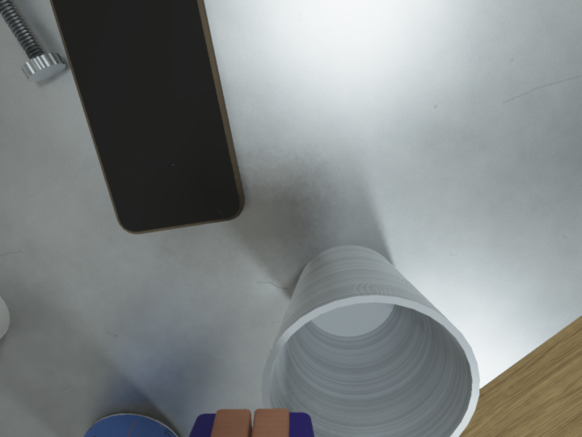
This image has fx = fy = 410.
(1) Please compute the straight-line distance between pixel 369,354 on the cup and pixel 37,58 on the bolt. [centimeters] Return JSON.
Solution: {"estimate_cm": 22.9}
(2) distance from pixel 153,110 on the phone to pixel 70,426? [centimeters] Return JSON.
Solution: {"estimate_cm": 22.7}
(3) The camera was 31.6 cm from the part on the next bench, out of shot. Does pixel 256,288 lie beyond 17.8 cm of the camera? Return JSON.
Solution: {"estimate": true}
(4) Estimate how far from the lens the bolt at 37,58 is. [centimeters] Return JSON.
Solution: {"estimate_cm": 19.6}
